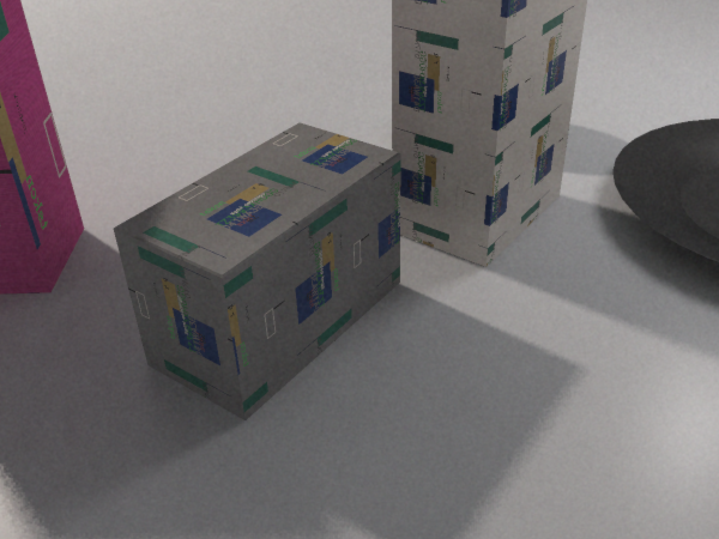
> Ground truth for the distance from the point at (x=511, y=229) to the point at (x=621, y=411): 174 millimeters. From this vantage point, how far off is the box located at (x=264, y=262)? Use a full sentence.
The box located at (x=264, y=262) sits 404 millimeters from the camera.
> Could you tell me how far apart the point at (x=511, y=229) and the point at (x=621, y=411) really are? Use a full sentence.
The vector from the point at (x=511, y=229) to the point at (x=621, y=411) has a length of 174 millimeters.
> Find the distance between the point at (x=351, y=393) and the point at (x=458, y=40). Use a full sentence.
Taking depth into account, the point at (x=351, y=393) and the point at (x=458, y=40) are 224 millimeters apart.
